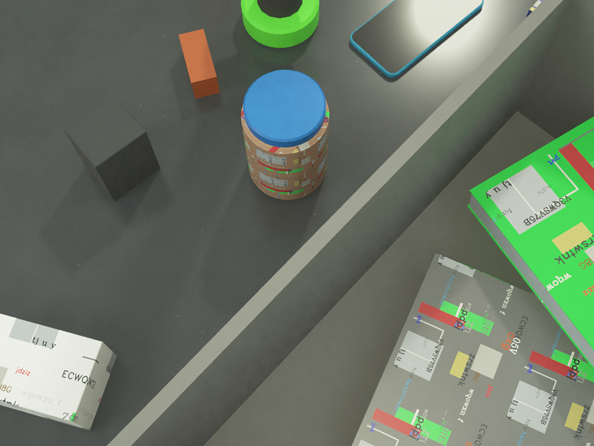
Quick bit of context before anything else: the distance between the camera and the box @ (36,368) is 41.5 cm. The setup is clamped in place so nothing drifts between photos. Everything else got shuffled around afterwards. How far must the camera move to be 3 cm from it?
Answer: 38.5 cm
